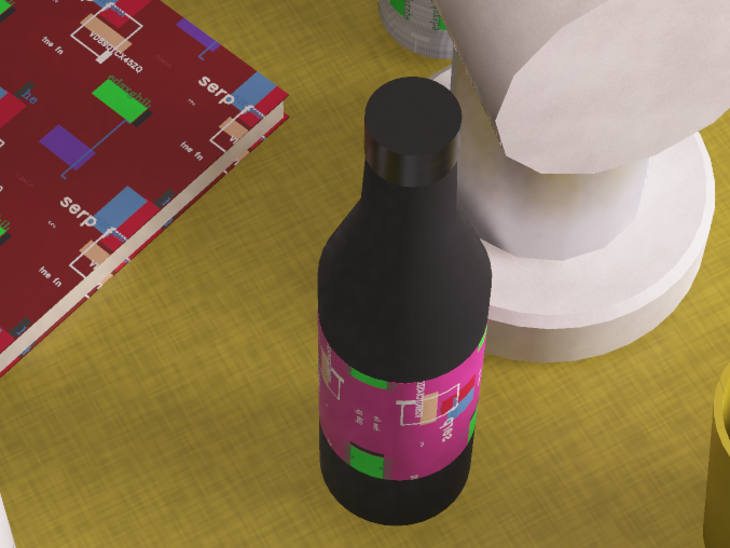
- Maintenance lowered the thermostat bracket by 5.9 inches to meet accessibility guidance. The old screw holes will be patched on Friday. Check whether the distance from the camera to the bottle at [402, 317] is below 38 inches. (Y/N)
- Y.
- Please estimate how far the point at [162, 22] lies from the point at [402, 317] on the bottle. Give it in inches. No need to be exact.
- 11 inches.
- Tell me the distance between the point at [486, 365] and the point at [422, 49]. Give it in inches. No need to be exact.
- 6 inches.
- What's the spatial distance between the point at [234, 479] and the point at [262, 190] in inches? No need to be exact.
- 5 inches.
